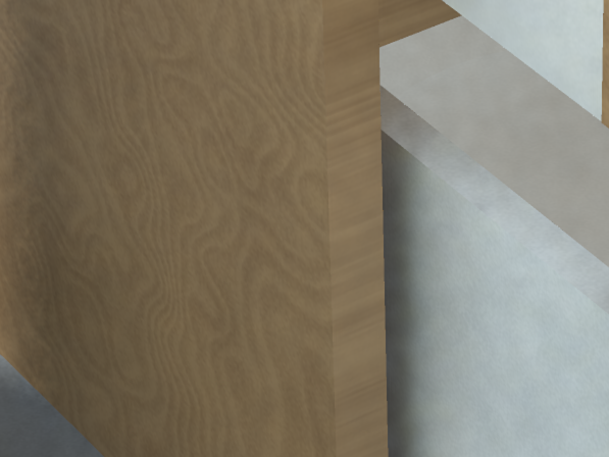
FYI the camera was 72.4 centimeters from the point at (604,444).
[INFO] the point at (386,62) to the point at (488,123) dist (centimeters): 3
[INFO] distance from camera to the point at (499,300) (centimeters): 73.8
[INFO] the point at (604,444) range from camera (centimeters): 72.4
